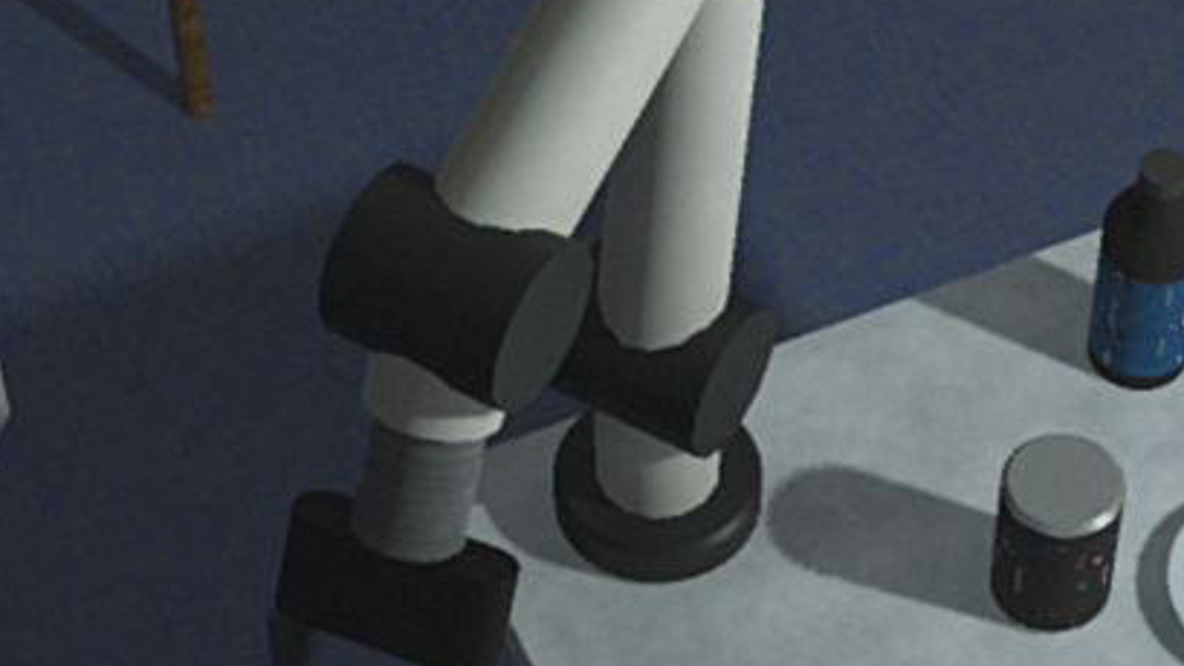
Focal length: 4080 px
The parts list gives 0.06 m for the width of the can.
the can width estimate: 0.06 m
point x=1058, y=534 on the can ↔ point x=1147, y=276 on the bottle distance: 0.17 m
